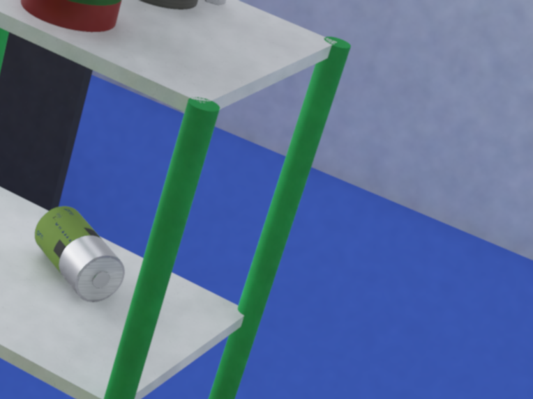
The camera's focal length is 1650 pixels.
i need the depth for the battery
988 mm.
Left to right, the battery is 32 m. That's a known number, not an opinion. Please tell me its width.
That 32 m doesn't fit this picture. I'd estimate 32 mm.
